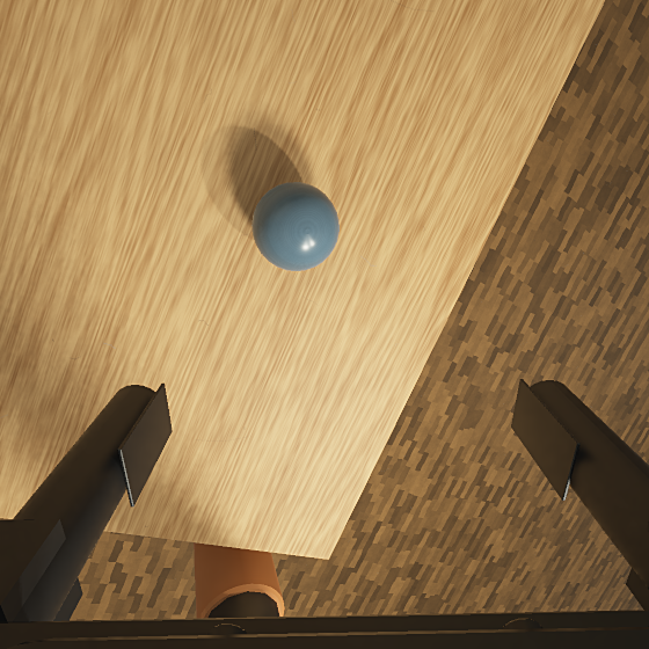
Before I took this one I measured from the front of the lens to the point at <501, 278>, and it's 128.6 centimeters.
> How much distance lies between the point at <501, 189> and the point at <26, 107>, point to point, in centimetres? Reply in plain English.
Straight line: 32.8 centimeters.
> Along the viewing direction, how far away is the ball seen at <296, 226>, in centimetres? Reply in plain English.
It's 25.1 centimeters away.
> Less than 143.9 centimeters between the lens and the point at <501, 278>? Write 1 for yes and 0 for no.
1
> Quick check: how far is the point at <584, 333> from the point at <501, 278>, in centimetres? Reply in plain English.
I get 42.4 centimeters.
